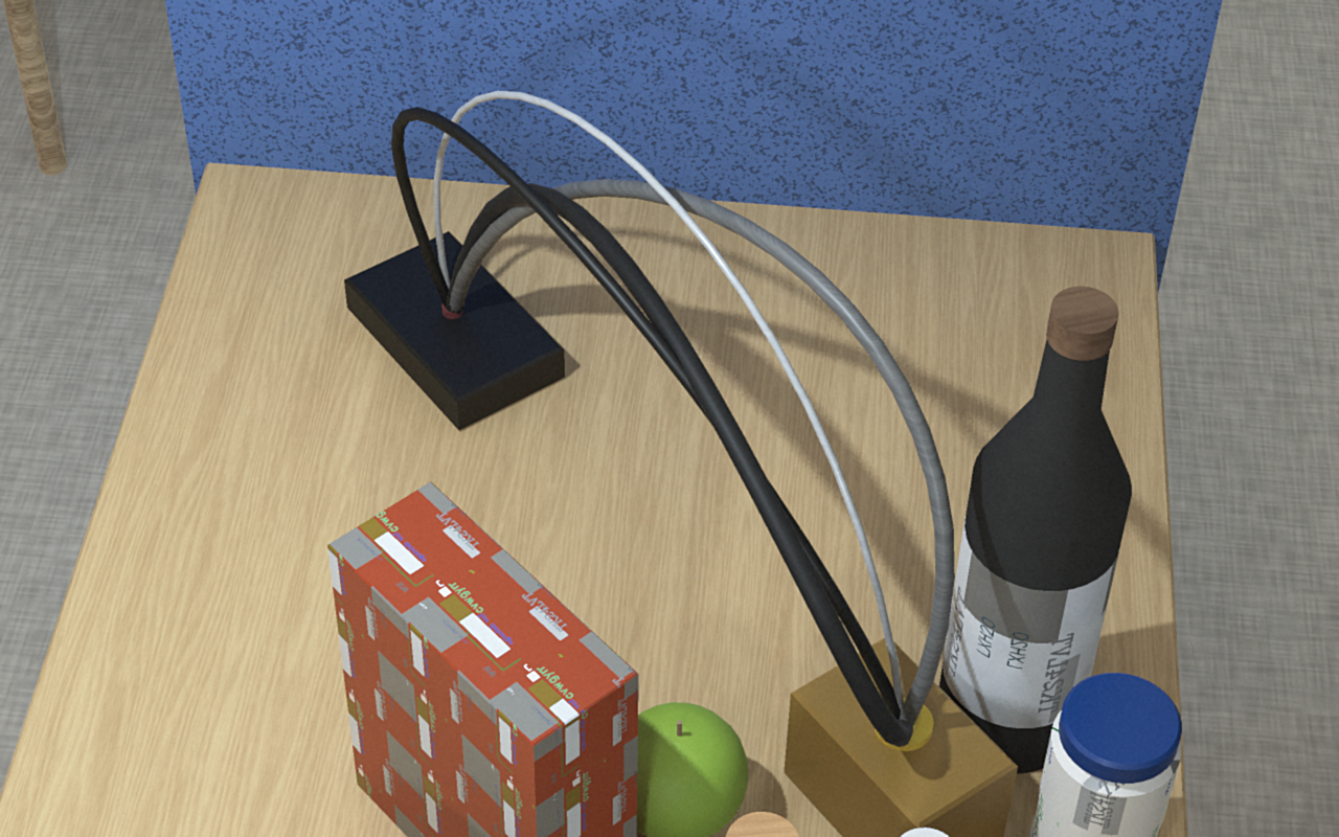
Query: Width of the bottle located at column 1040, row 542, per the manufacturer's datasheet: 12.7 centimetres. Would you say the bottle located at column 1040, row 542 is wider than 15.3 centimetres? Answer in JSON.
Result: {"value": false}
